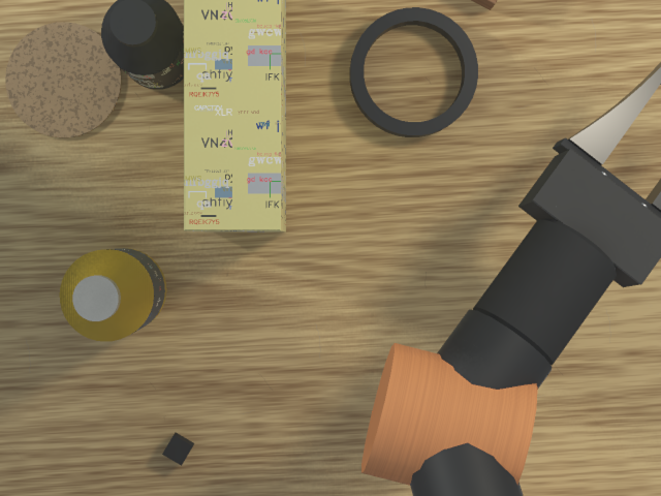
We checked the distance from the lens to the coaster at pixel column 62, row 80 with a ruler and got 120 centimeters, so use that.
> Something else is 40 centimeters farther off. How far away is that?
160 centimeters
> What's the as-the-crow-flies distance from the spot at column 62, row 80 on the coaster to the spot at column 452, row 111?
approximately 30.3 centimeters
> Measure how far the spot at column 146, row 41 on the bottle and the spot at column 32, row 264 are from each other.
approximately 25.3 centimeters
